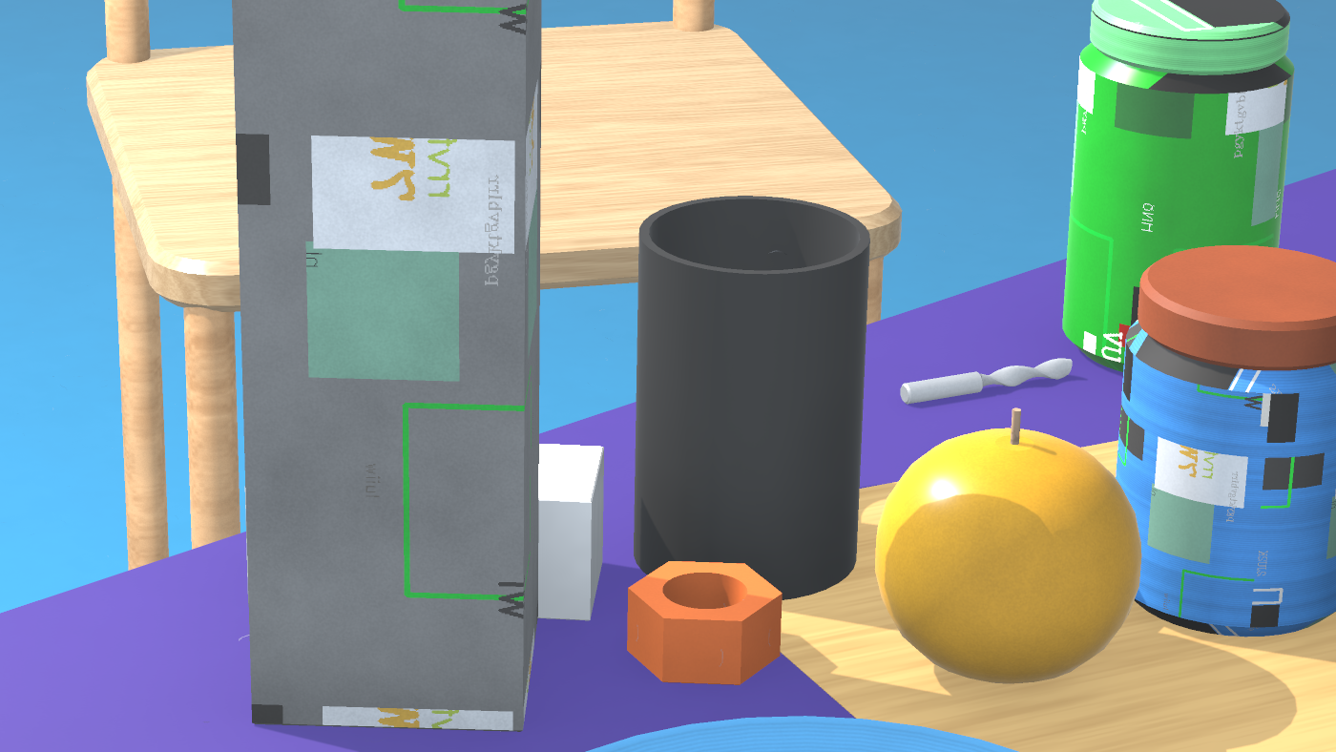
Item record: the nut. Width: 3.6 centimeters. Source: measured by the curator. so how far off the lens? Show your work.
Real size = 3.6 cm, as given
Opposite edges: (628, 620), (779, 625)
Size in pixels = √((779 - 628)² + (625 - 620)²) = 151 px
Focal length ≈ 3550 px
Depth = focal length × real size / size in pixels = 3550 × 3.6 / 151 = 84.6 cm
